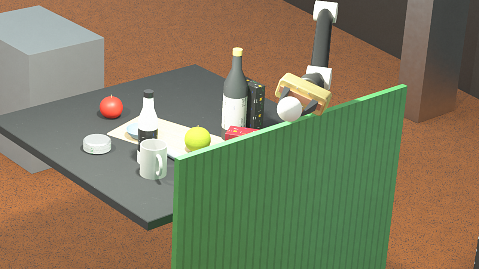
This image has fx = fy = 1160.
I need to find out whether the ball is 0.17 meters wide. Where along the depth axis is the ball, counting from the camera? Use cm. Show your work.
Physical size ≈ 6.5 cm
Endpoints: (277, 109), (302, 109)
Size in pixels = 302 - 277 = 25 px
Depth = focal length · physical size / size in pixels = 1160 · 6.5 / 25 = 301.6 cm
